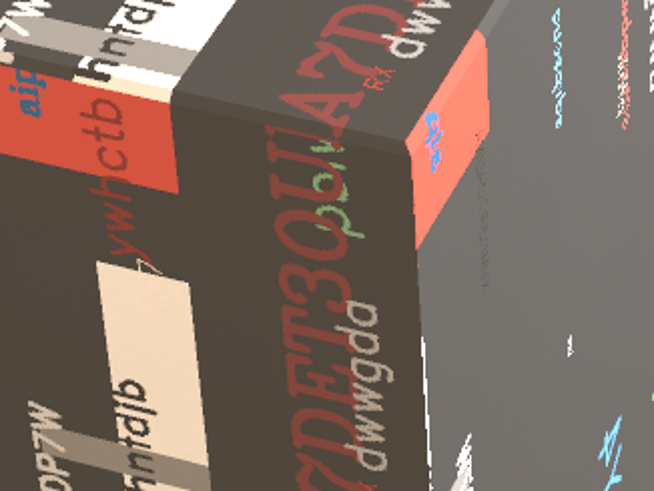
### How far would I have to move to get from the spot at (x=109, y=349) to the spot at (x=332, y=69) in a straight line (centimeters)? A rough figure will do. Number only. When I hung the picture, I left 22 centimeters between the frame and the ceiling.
4

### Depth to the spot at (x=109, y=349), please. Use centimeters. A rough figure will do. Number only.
33

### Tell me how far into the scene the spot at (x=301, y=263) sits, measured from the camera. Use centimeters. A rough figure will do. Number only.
32

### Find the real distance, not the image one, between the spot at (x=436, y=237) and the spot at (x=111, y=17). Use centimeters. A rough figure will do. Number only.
3

